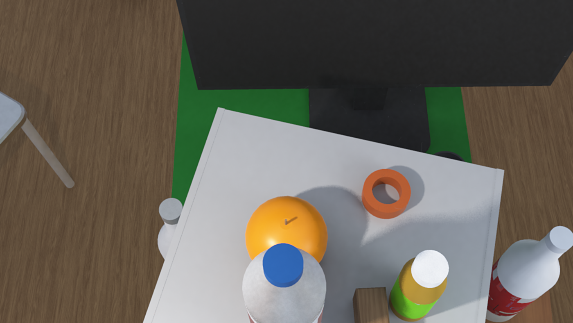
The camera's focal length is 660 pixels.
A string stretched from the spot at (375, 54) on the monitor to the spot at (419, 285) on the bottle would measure 21.8 in.
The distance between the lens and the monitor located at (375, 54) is 41.6 in.
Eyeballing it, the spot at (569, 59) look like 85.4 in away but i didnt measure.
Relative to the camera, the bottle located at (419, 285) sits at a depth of 22.9 in.
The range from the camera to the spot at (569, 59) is 92.8 in.
